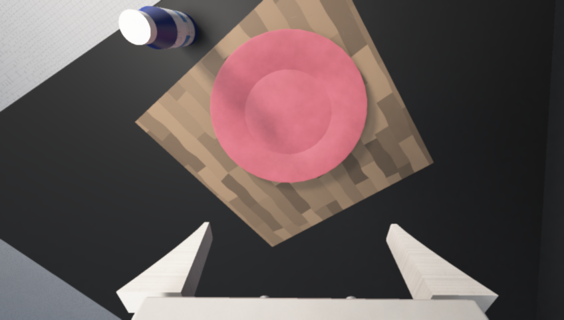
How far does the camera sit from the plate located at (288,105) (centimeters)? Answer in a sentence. Measured from the camera, the plate located at (288,105) is 37.9 cm away.
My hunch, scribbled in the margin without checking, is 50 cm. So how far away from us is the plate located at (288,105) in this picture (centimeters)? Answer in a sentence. The z-distance from the camera to the plate located at (288,105) is 37.9 cm.
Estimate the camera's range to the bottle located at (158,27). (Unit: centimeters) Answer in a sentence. The scene depth at the bottle located at (158,27) is 24.1 cm.
